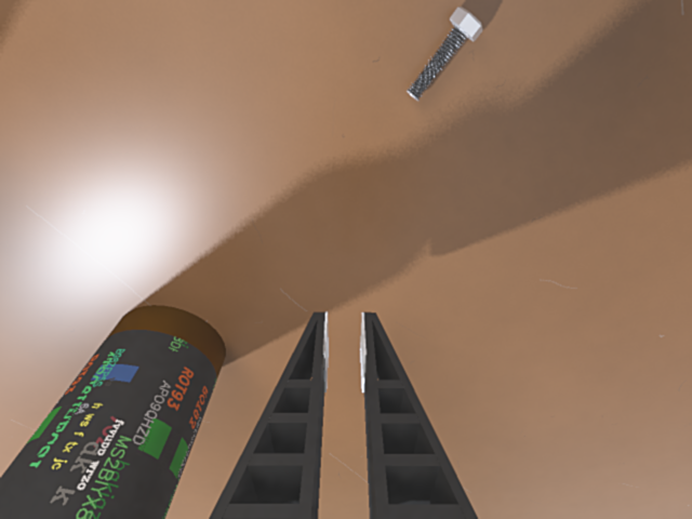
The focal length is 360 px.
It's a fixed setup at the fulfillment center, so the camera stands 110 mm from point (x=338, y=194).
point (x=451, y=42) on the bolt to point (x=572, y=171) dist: 53 mm
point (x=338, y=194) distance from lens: 110 mm
